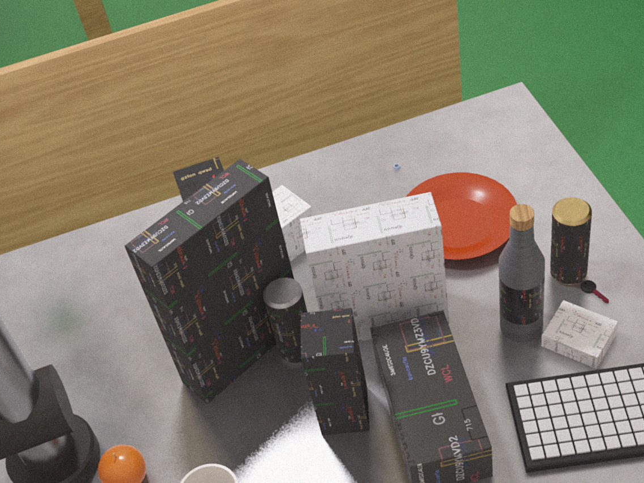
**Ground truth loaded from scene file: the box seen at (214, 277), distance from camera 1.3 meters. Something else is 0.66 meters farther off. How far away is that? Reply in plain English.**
It works out to 1.96 meters.

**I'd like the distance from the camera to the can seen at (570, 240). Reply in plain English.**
It's 1.4 meters away.

